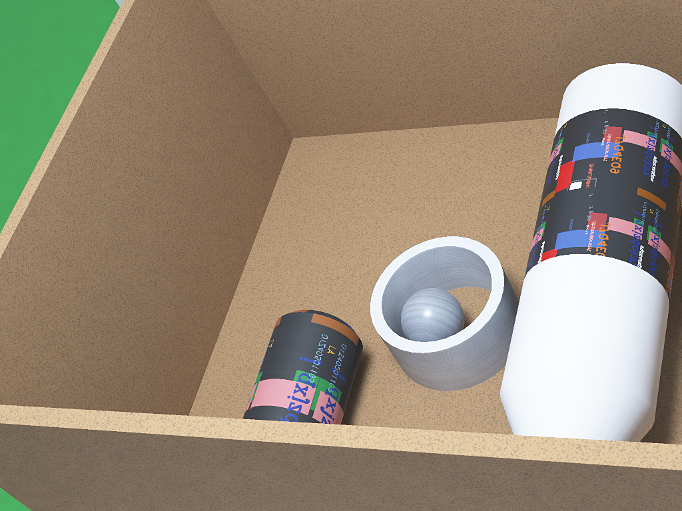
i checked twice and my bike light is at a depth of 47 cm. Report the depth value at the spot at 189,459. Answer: about 54.2 cm
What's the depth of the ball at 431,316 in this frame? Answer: about 73.4 cm
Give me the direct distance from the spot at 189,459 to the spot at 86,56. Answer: about 234.5 cm
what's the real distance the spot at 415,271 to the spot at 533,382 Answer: about 16.8 cm
